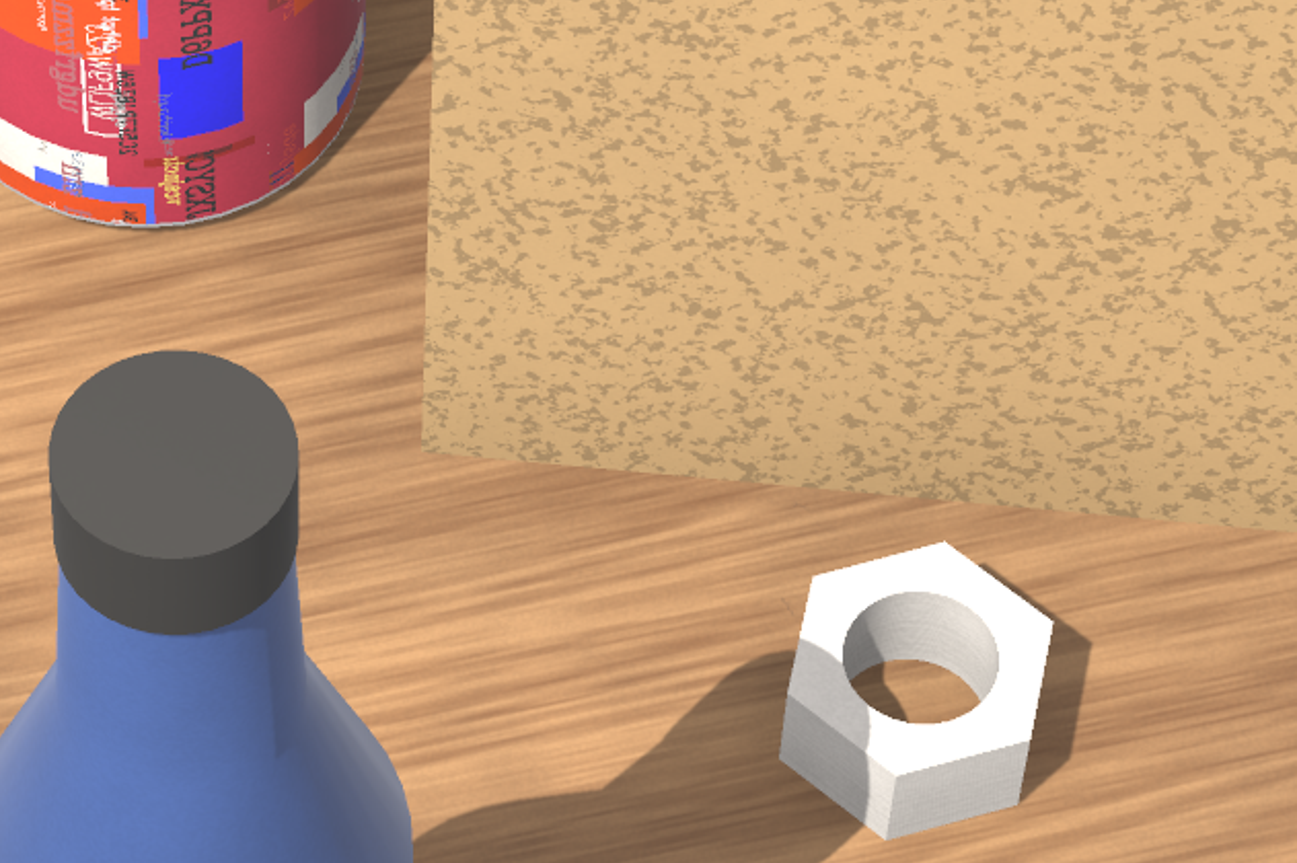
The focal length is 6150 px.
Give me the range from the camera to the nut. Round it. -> Roughly 0.98 m.
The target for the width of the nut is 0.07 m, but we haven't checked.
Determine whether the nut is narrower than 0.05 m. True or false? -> True.
